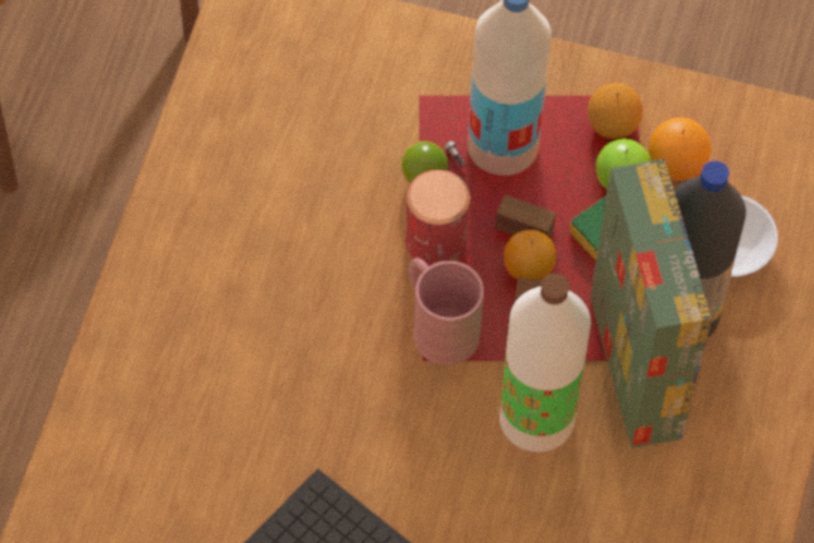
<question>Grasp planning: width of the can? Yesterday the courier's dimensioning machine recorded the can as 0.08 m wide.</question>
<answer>0.08 m</answer>
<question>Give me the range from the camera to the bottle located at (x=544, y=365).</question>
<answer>3.26 m</answer>
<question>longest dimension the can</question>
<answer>0.13 m</answer>
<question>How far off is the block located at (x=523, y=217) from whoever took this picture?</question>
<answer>3.57 m</answer>
